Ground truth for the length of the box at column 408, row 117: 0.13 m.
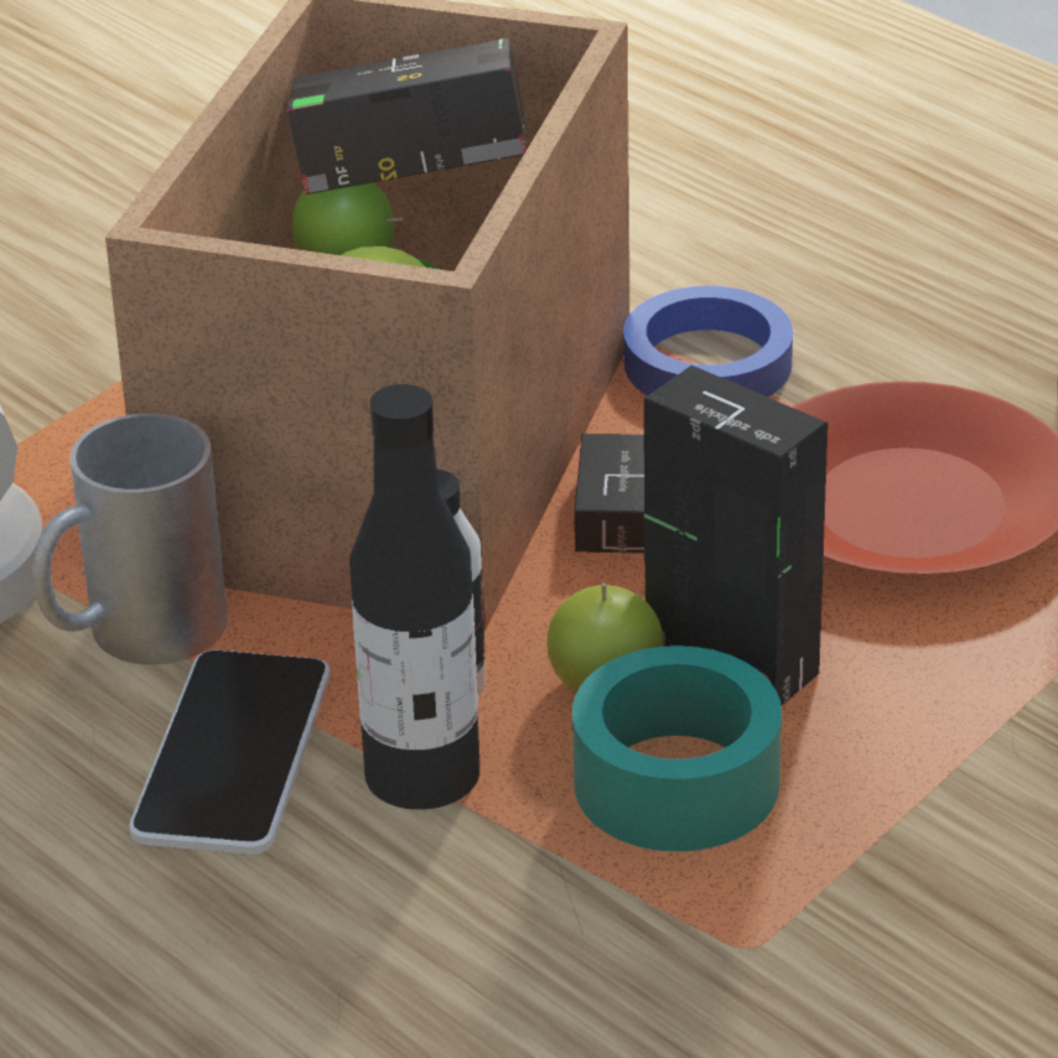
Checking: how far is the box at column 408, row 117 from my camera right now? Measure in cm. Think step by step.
Actual size = 13.0 cm (your figure)
Opposite edges: (293, 137), (521, 95)
Size in pixels = sqrt((521 - 293)**2 + (137 - 95)**2) = 232 px
Focal length ~ 3310 px
Distance = focal length * actual size / size in pixels = 3310 * 13.0 / 232 = 185.5 cm
